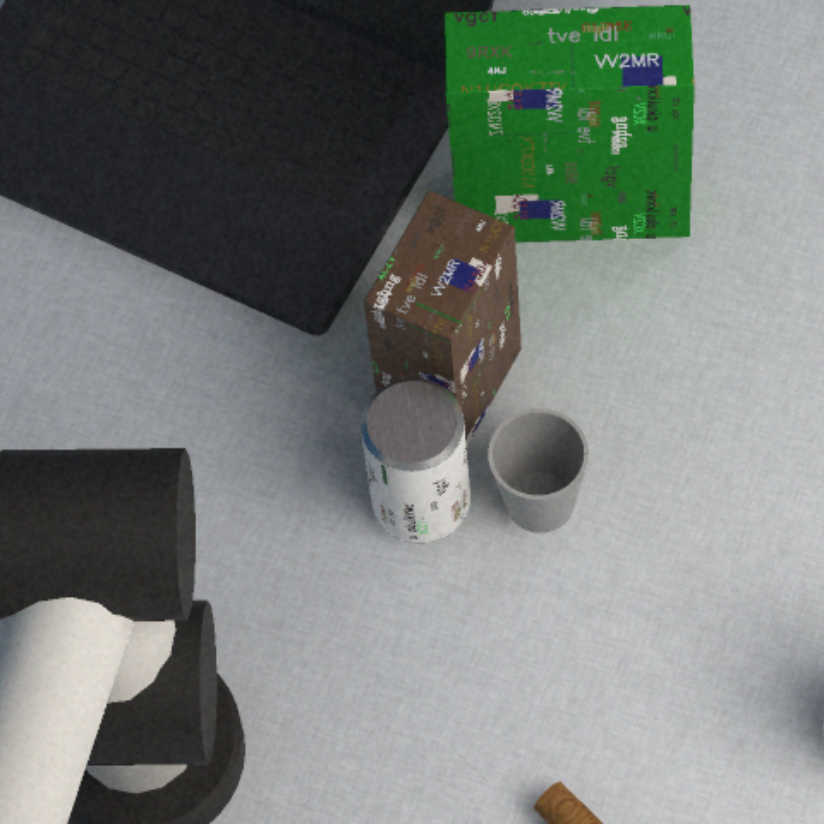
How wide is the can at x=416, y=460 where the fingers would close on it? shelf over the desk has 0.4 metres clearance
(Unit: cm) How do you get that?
Distance from the camera ≈ 240.9 cm
Edges: (366, 467), (466, 453)
Size in pixels = √((466 − 366)² + (467 − 453)²) = 101 px
Focal length ≈ 3760 px
Actual size = distance from the camera × size in pixels / focal length = 240.9 × 101 / 3760 = 6.5 cm
